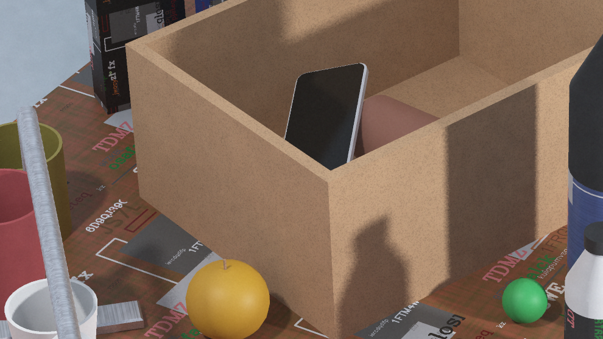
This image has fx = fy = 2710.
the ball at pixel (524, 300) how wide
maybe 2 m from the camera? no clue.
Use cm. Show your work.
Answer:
Distance from the camera ≈ 235.8 cm
Endpoints: (502, 300), (547, 300)
Size in the image = 547 − 502 = 45 px
Physical size = distance from the camera × size in the image ÷ focal length = 235.8 × 45 ÷ 2710 = 3.9 cm
